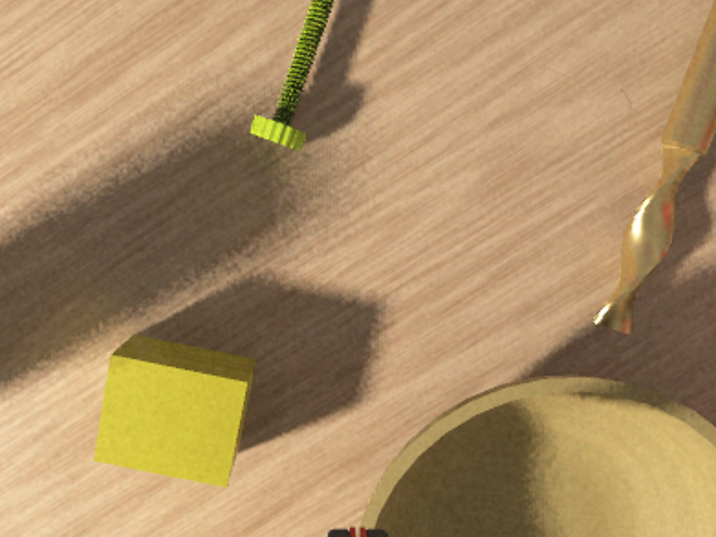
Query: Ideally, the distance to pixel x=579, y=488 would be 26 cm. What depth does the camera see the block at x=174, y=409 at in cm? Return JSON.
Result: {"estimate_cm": 17.1}
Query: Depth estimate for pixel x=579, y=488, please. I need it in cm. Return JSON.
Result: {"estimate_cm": 19.5}
